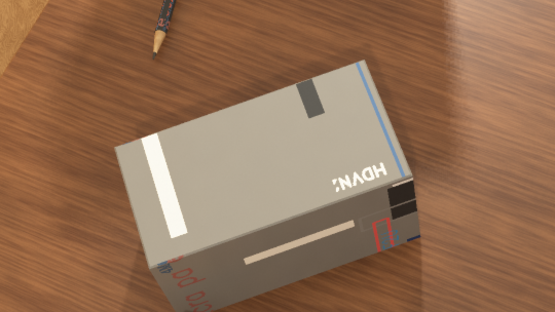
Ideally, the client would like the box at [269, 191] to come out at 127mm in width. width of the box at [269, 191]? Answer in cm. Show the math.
Distance ≈ 62.5 cm
Endpoints: (140, 237), (400, 145)
Size in pixels = √((400 − 140)² + (237 − 145)²) = 276 px
Focal length ≈ 1350 px
Real size = distance × size in pixels ÷ focal length = 62.5 × 276 ÷ 1350 = 12.8 cm
